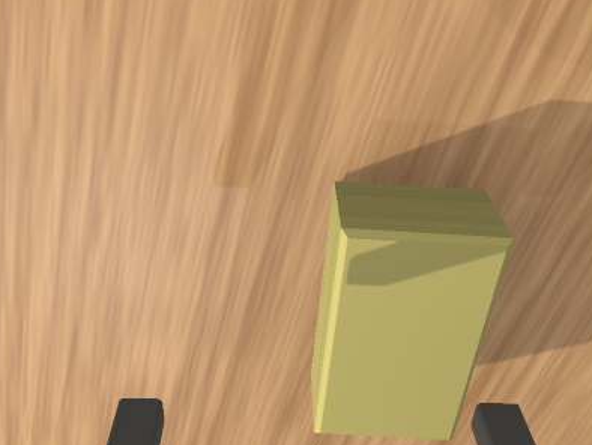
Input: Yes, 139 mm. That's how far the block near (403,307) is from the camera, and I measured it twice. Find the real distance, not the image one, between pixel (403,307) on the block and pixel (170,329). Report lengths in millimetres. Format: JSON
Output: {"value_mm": 70}
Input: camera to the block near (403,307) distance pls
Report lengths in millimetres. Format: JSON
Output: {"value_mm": 139}
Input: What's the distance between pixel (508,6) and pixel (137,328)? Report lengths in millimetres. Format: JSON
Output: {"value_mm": 124}
